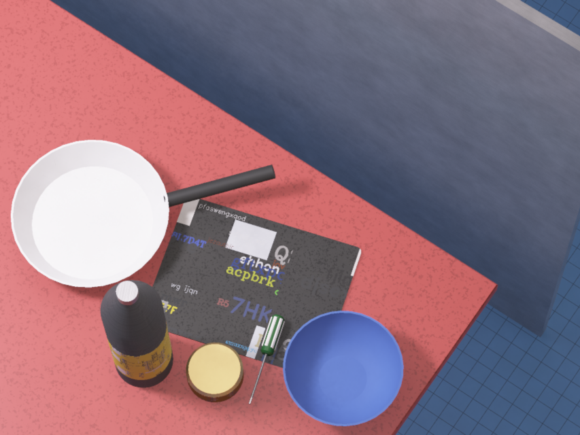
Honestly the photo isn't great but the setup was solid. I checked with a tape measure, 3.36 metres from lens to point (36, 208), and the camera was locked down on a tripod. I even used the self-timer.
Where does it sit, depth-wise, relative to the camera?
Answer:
3.36 metres
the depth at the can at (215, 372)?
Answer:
around 3.23 metres
